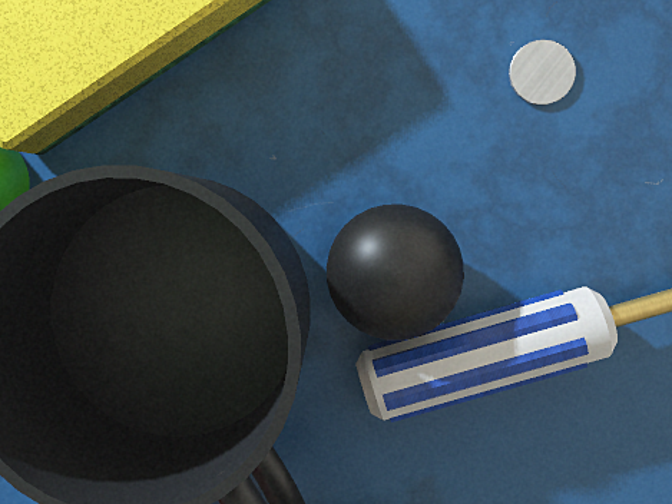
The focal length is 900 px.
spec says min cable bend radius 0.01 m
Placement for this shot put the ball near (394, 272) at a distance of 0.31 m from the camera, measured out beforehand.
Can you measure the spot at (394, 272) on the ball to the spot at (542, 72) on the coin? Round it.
About 0.11 m.
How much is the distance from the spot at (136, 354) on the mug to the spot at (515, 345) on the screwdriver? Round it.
About 0.15 m.
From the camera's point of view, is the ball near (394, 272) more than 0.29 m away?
Yes.
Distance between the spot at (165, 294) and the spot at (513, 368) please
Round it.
About 0.14 m.
